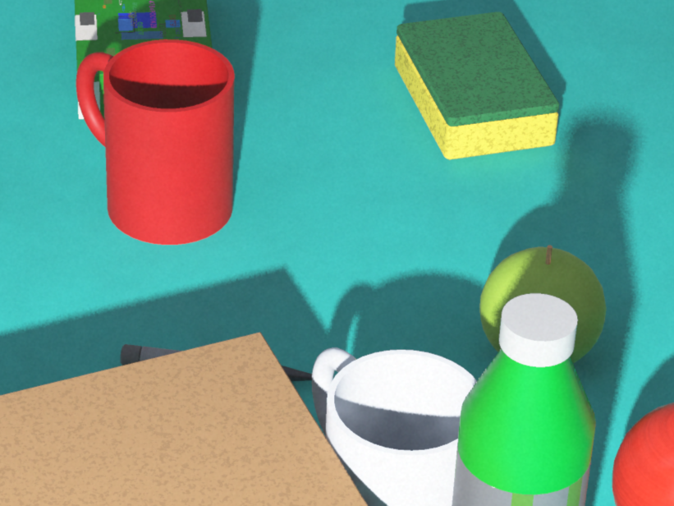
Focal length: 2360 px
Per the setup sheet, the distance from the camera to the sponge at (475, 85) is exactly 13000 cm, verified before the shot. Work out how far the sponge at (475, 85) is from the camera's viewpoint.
13000 cm can't be right. It looks like about 133 cm.
